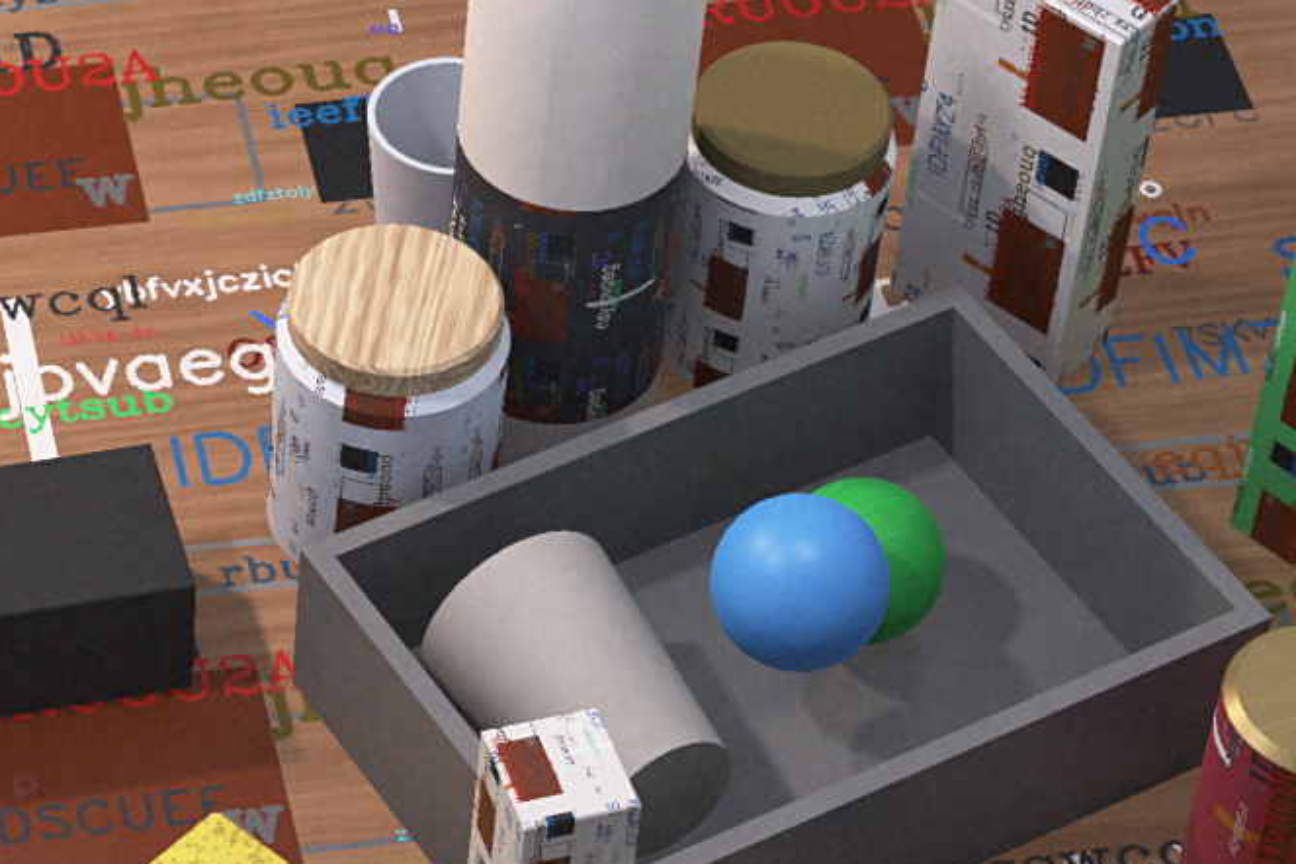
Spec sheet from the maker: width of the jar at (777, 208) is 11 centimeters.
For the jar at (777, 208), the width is 11 centimeters.
